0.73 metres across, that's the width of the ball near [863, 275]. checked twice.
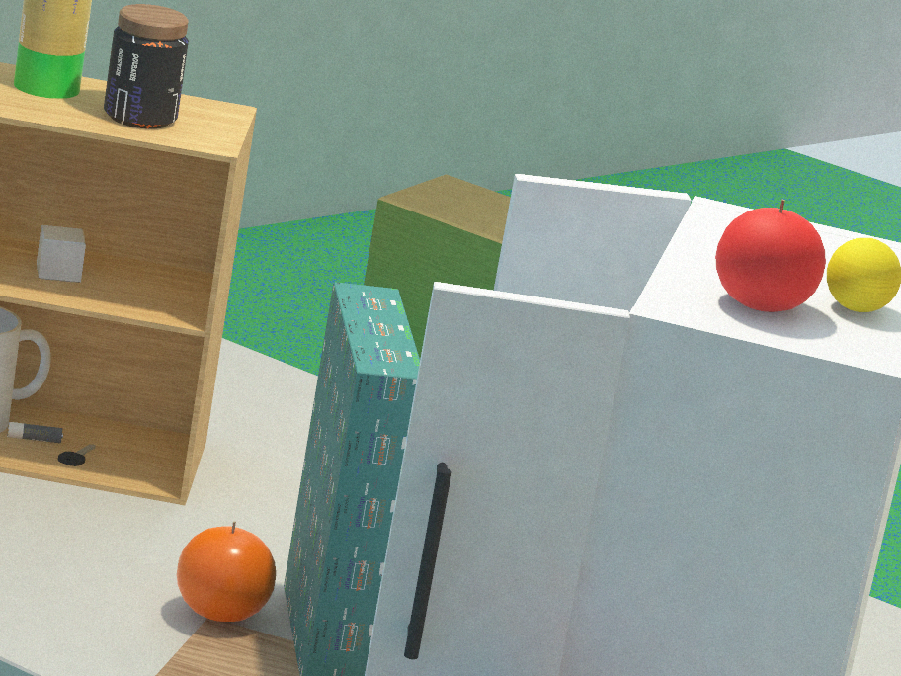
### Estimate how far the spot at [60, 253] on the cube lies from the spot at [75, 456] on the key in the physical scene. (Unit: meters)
About 0.19 metres.

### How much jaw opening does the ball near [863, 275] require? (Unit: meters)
It looks closer to 0.05 metres, so I'd double-check that 0.73 metres.

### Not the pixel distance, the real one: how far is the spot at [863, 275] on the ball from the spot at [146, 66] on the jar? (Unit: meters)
About 0.73 metres.

